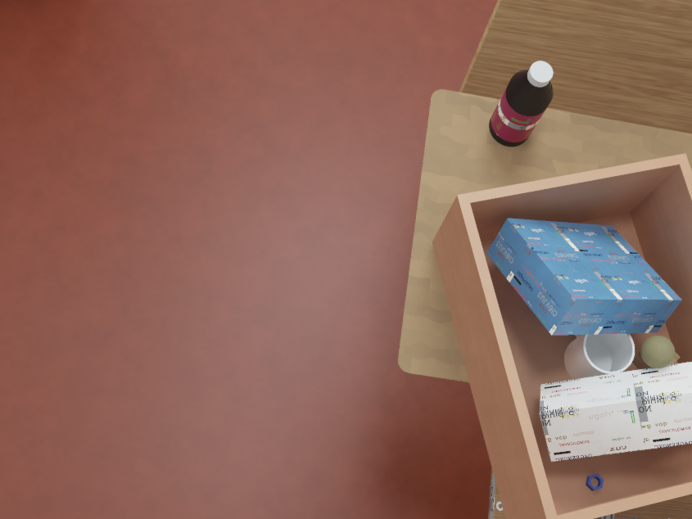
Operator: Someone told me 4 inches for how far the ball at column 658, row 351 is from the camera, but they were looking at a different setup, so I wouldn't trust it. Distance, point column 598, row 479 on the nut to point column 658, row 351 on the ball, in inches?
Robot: Around 8 inches
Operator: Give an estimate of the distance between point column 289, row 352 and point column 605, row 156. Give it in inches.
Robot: Around 38 inches
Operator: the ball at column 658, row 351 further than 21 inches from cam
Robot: Yes
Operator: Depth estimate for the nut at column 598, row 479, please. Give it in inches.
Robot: Around 49 inches
